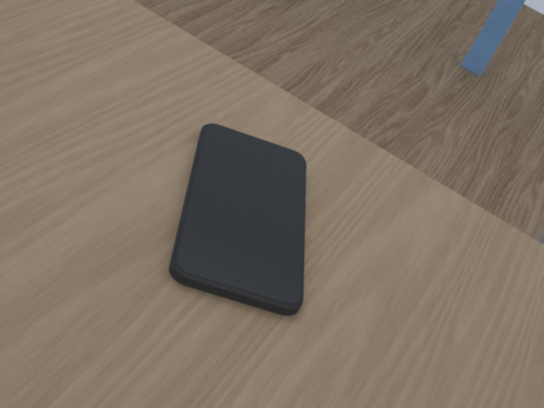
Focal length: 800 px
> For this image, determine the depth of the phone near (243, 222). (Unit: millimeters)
428
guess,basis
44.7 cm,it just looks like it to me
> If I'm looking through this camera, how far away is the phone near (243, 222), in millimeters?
428
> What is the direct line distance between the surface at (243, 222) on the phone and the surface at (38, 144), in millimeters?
118
